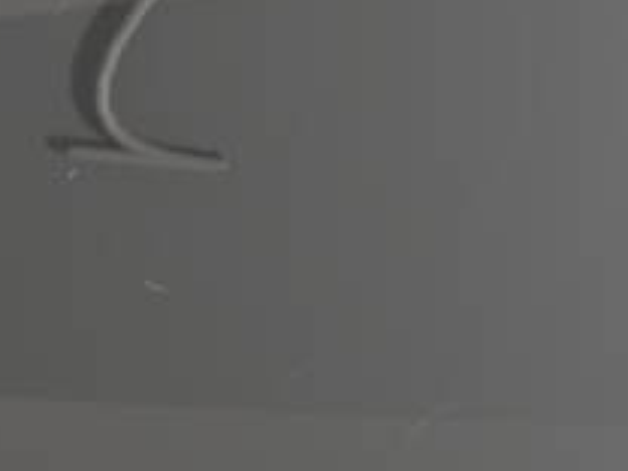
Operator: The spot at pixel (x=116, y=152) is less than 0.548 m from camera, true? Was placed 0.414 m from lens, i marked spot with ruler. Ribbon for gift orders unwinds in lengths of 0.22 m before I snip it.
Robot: Yes
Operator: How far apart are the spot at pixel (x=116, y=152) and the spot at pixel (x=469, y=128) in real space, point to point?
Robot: 0.1 m
